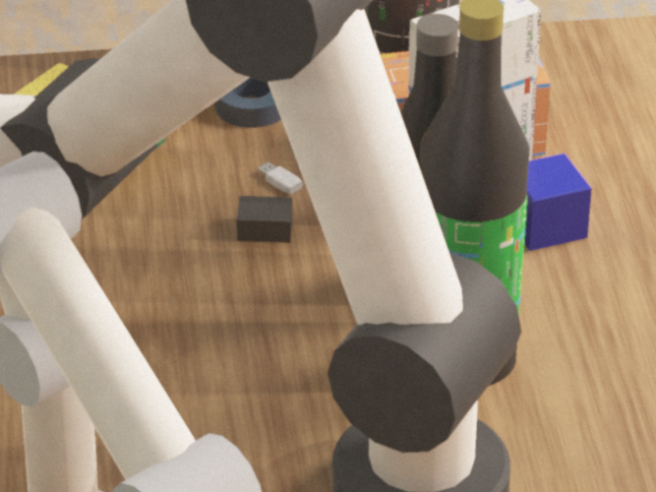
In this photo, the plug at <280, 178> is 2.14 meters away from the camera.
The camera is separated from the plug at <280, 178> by 2.14 meters.
